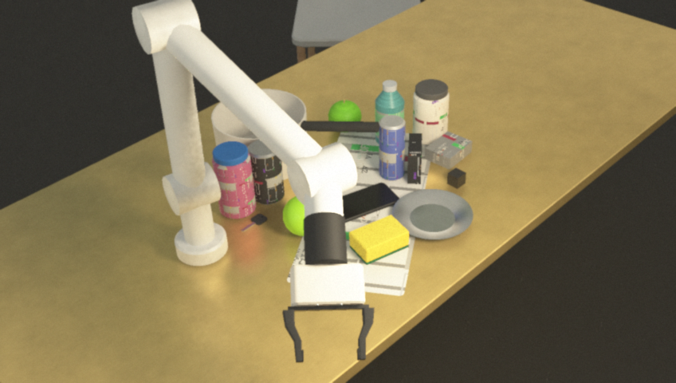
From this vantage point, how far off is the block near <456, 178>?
~167.6 cm
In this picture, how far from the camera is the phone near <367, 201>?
~165.3 cm
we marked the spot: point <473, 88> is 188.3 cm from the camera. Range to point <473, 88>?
188.3 cm
